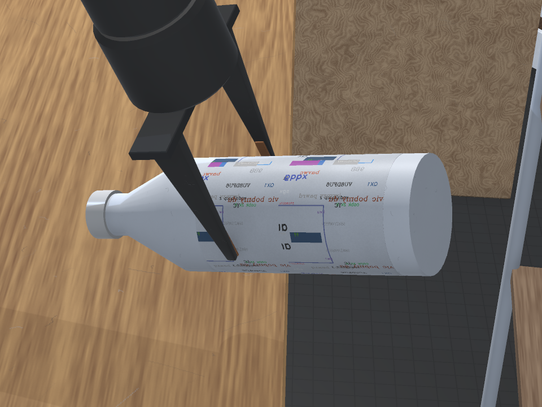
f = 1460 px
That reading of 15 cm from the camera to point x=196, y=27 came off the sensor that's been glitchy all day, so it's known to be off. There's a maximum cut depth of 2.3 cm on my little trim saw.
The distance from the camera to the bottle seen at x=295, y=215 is 80 cm.
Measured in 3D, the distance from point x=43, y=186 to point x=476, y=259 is 139 cm.
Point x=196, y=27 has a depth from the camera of 73 cm.
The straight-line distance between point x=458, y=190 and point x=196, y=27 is 183 cm.
